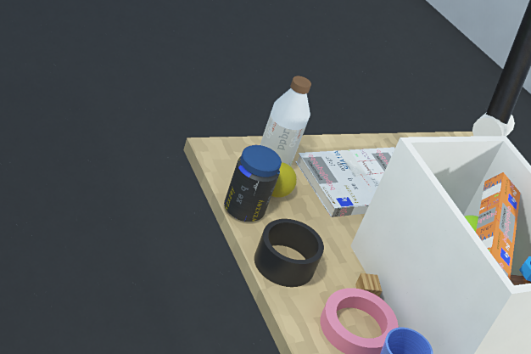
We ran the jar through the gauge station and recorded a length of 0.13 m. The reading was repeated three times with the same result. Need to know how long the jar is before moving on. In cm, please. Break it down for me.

Actual size = 13.0 cm (your figure)
There's nothing to calculate: the length is 13.0 cm.
